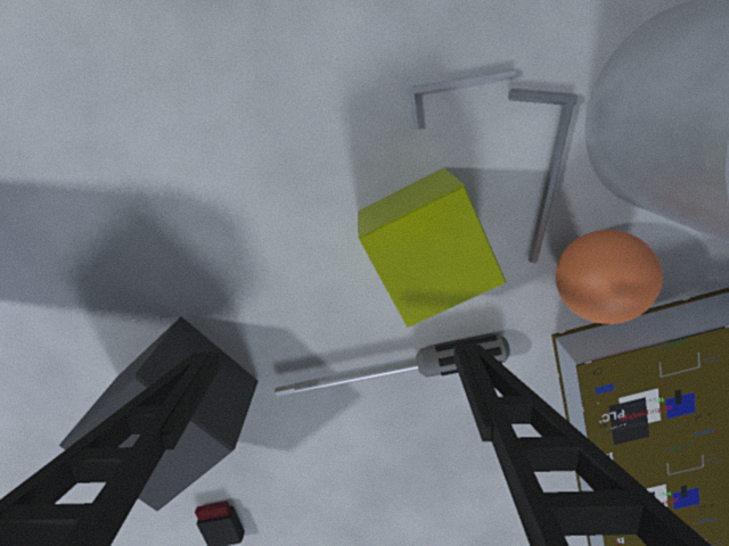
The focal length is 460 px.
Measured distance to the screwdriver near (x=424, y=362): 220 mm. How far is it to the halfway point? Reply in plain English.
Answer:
That comes to 110 mm.
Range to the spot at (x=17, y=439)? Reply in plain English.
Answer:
The range from the camera to the spot at (x=17, y=439) is 250 mm.
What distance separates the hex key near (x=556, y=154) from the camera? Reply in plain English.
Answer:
The camera is separated from the hex key near (x=556, y=154) by 194 mm.
